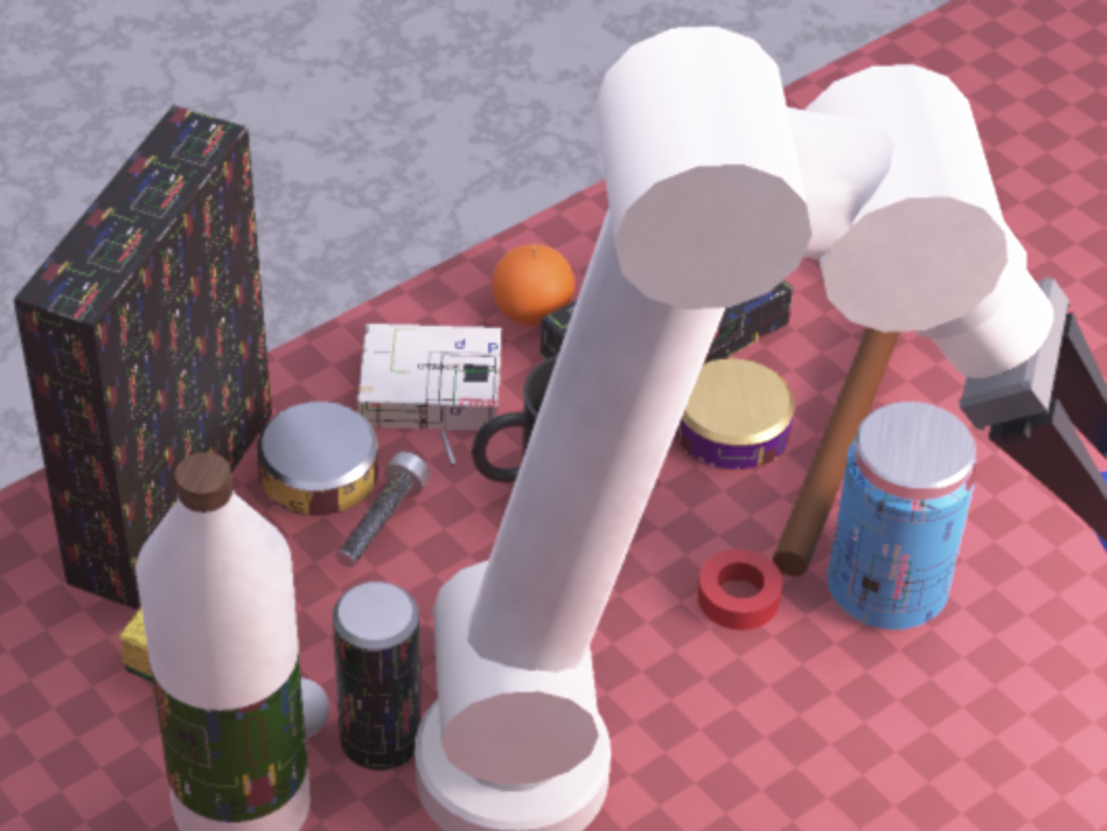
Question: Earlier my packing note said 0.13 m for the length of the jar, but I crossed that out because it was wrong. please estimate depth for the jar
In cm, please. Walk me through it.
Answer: Real size ≈ 15.8 cm
Endpoints: (882, 628), (922, 403)
Apparent size = sqrt((922 - 882)^2 + (628 - 403)^2) = 229 px
Focal length ≈ 2480 px
Depth = focal length * real size / apparent size = 2480 * 15.8 / 229 = 171.1 cm
